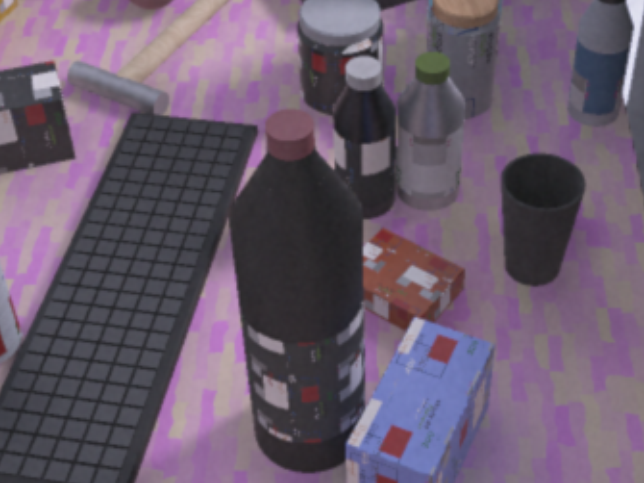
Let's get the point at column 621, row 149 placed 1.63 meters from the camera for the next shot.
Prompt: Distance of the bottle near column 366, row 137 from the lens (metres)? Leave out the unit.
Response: 1.046

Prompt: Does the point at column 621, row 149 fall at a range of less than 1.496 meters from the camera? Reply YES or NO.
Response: YES

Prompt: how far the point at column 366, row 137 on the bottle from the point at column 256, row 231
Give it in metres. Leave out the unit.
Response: 0.303

